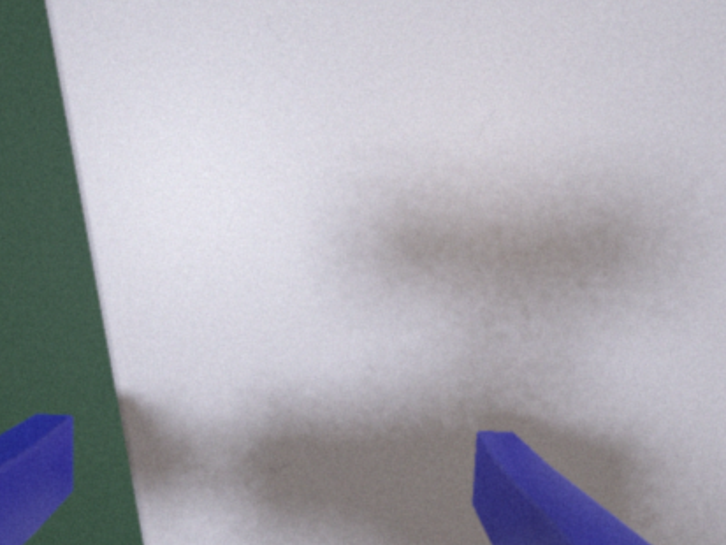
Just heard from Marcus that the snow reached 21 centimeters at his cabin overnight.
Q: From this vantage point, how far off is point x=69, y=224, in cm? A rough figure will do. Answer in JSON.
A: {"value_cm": 104}
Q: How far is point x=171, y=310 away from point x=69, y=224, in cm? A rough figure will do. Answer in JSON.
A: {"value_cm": 96}
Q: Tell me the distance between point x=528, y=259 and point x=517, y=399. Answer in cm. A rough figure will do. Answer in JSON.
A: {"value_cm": 4}
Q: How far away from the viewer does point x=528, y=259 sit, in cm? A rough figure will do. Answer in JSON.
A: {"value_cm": 18}
